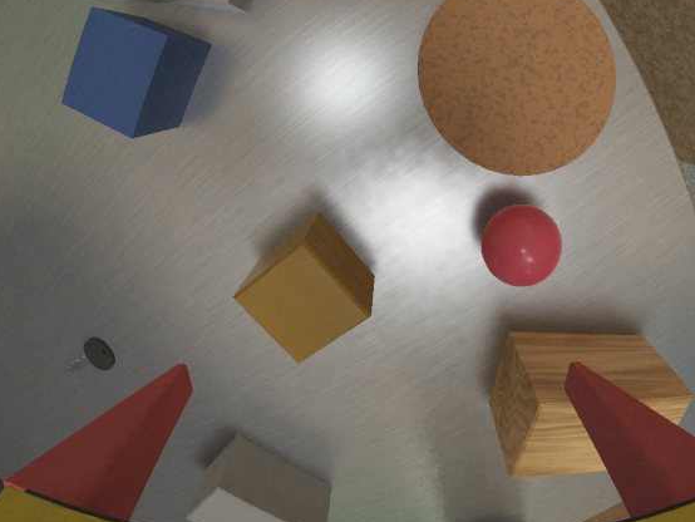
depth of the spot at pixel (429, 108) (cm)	18.8
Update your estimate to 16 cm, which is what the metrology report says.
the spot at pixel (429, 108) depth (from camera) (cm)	16
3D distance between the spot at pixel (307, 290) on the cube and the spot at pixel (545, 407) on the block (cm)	10.2
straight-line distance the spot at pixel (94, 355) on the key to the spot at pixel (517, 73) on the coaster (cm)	27.5
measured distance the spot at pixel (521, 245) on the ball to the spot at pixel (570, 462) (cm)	10.4
